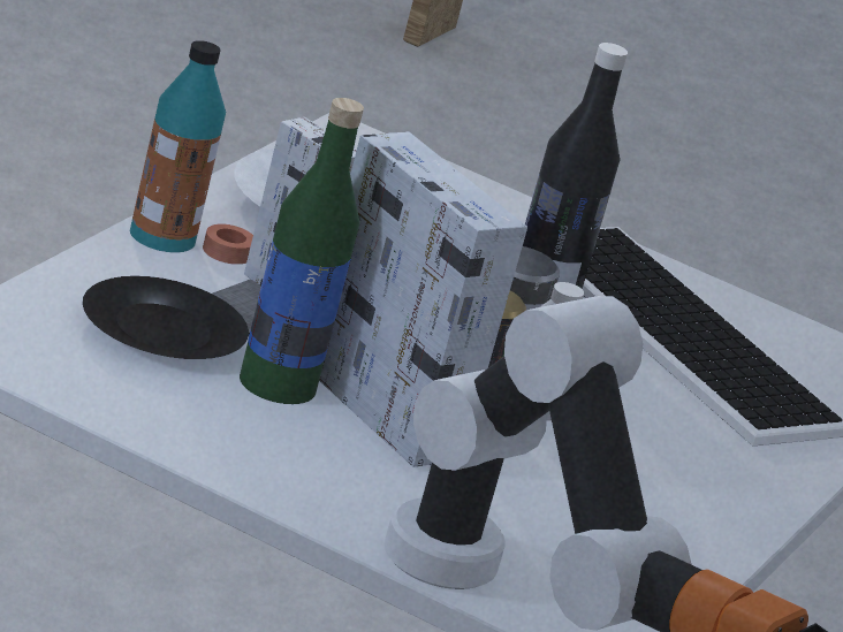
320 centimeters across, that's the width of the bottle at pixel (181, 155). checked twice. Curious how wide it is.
That 320 centimeters doesn't fit this picture. I'd estimate 7 centimeters.

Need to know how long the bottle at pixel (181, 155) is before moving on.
Roughly 23 centimeters.

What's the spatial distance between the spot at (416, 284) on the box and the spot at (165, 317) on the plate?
Around 30 centimeters.

